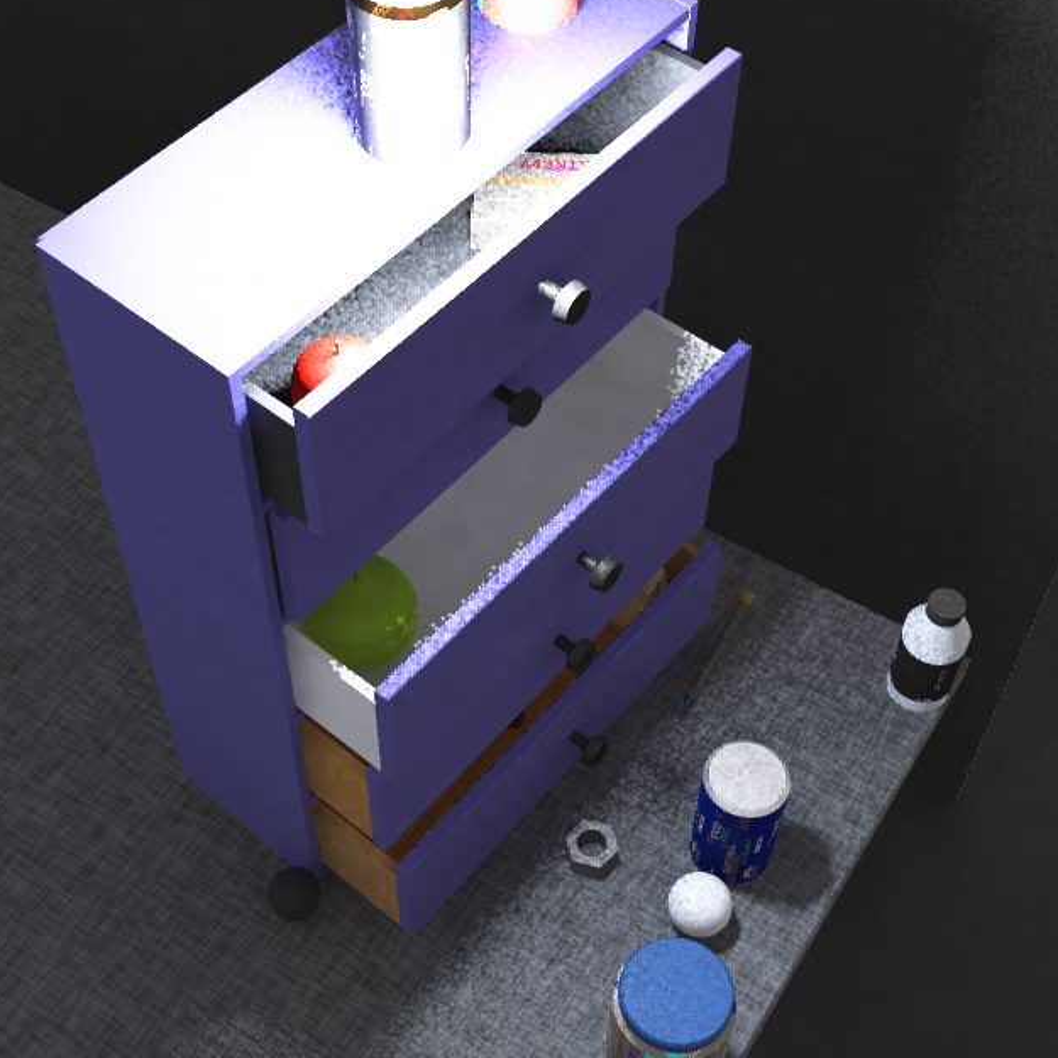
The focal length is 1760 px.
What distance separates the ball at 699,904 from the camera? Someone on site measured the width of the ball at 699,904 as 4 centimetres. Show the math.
Physical size = 4.0 cm (your figure)
Edges: (677, 926), (722, 882)
Apparent size = sqrt((722 - 677)^2 + (926 - 882)^2) = 63 px
Depth = focal length * physical size / apparent size = 1760 * 4.0 / 63 = 111.7 cm
